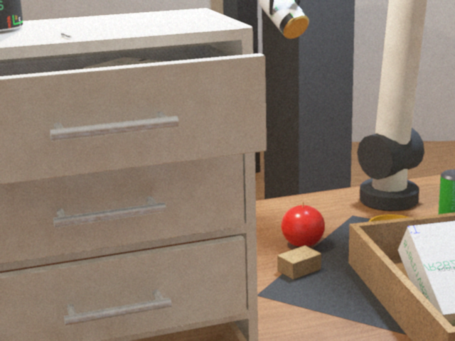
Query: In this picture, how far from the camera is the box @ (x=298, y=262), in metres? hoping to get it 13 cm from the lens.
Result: Roughly 1.35 metres.
